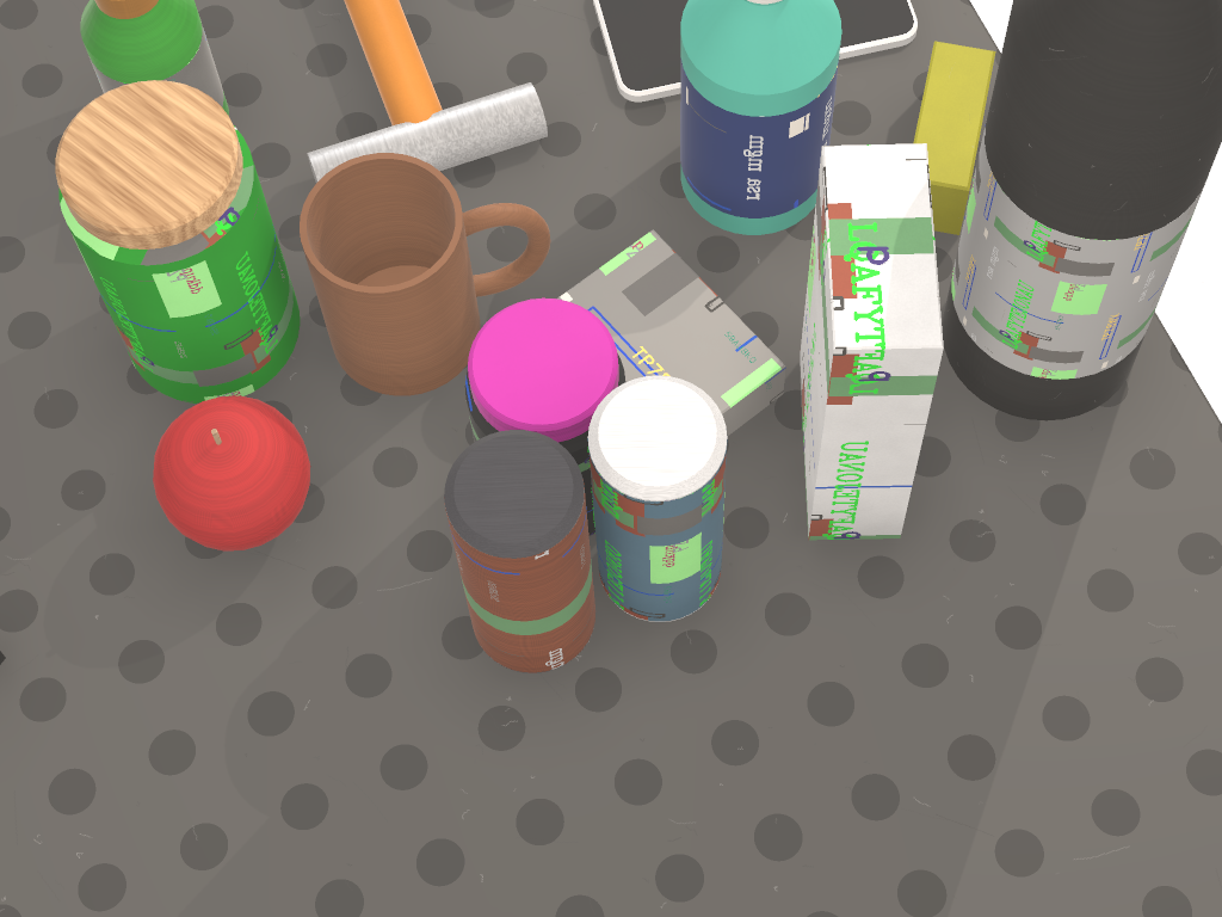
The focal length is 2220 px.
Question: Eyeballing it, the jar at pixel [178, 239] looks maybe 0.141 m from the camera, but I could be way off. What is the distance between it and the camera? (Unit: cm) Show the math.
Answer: Real size ≈ 7.8 cm
Edge pixels: (94, 282), (265, 201)
Size in pixels = √((265 - 94)² + (282 - 201)²) = 189 px
Distance = focal length · real size / size in pixels = 2220 · 7.8 / 189 = 91.6 cm
